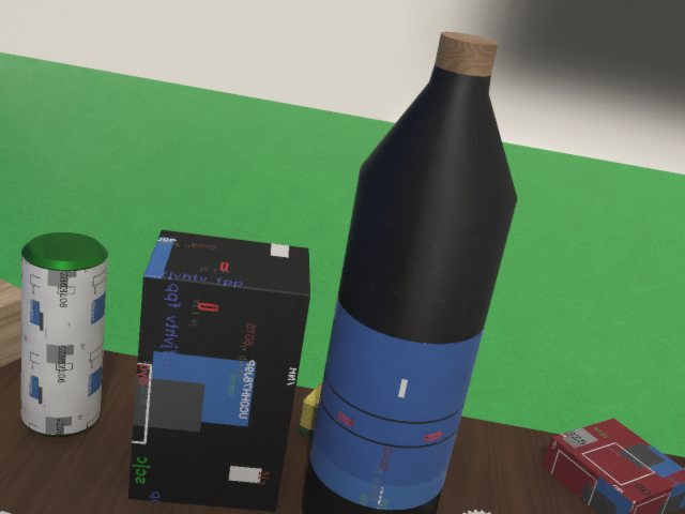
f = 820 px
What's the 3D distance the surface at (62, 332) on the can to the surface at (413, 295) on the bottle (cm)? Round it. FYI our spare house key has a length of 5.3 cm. Approx. 24 cm.
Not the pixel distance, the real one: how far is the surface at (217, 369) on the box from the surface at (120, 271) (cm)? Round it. Approx. 217 cm.
